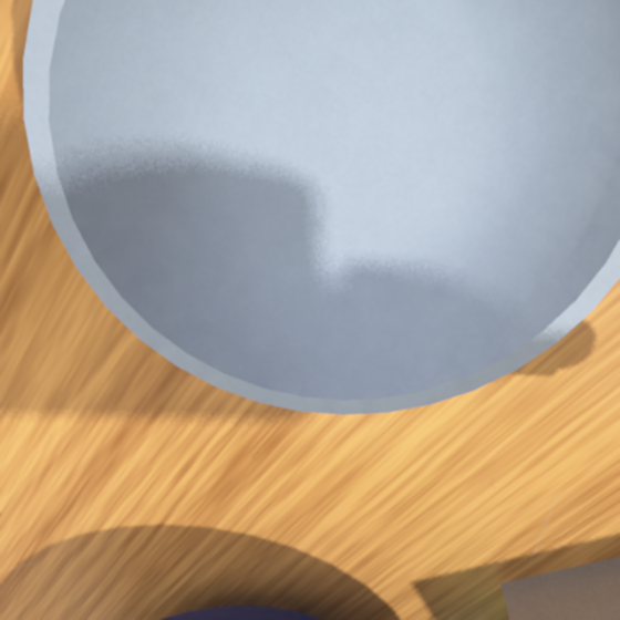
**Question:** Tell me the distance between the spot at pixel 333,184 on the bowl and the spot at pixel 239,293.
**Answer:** 23 millimeters

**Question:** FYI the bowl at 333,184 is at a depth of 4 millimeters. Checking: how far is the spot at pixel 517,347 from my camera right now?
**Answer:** 86 millimeters

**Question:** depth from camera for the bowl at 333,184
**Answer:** I think there's been a mix-up: it looks like 93 millimeters, not 4 millimeters.

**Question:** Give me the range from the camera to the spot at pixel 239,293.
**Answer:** 97 millimeters

